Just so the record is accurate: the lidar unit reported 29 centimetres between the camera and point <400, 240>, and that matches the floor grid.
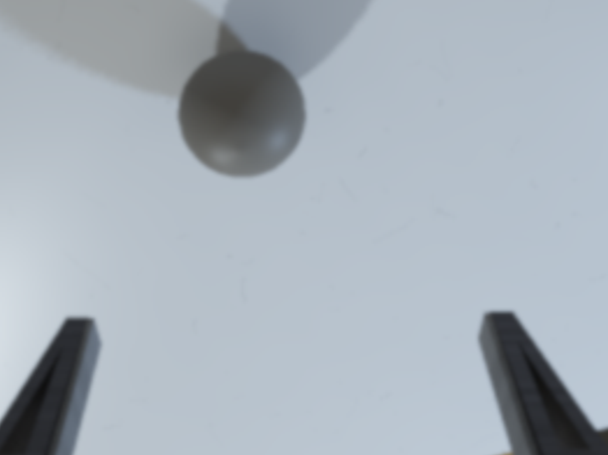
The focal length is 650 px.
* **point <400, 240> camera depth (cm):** 29
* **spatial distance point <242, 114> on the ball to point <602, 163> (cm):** 15.7
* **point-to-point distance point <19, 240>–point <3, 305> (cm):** 4.4
